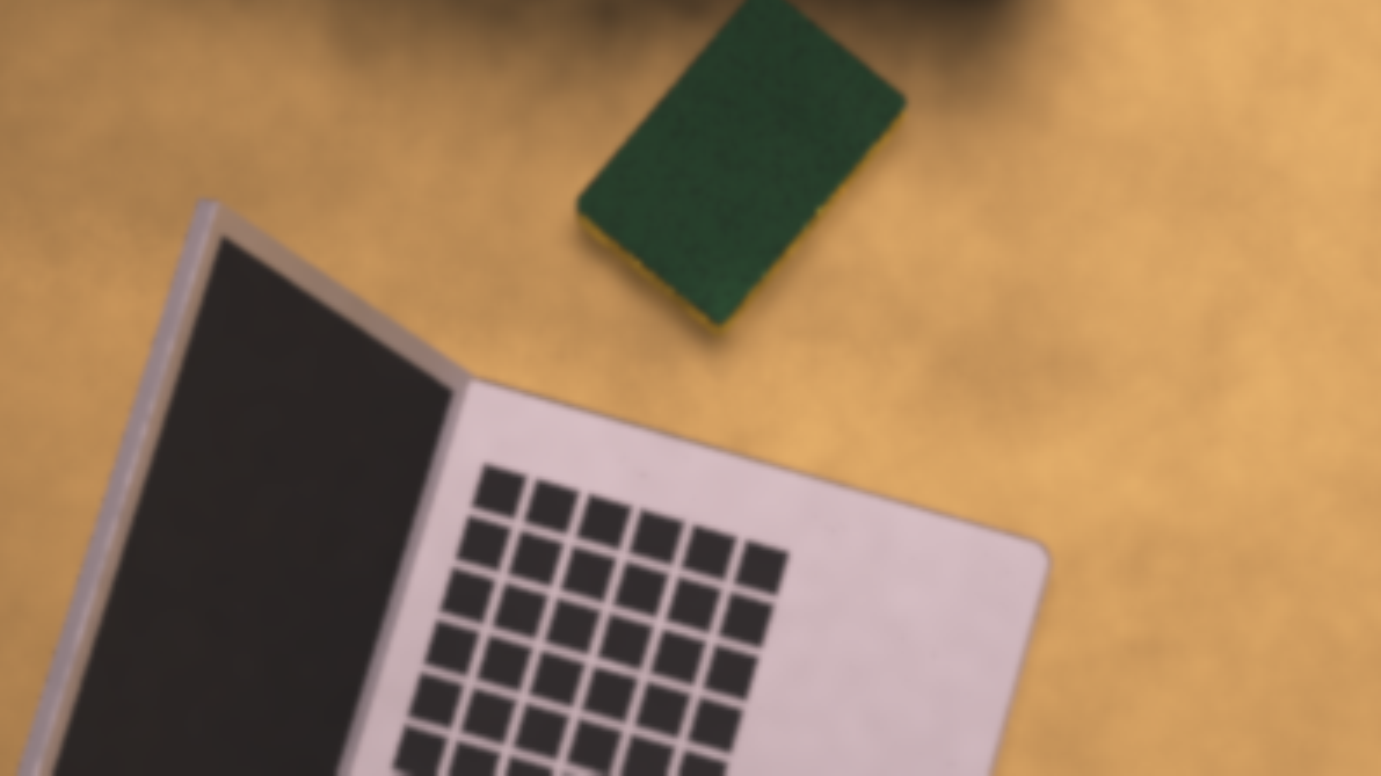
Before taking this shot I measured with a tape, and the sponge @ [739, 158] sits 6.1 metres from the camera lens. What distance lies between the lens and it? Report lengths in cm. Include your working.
Distance from the camera = 610.0 cm (as stated)
So the depth is 610.0 cm.
